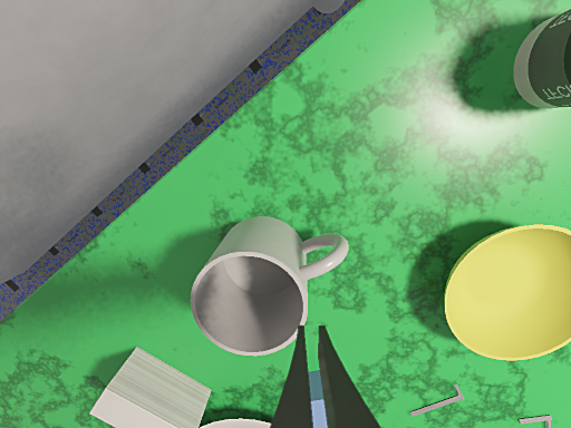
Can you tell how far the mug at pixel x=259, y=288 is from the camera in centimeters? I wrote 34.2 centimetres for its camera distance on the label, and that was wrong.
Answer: 27.9 centimetres.
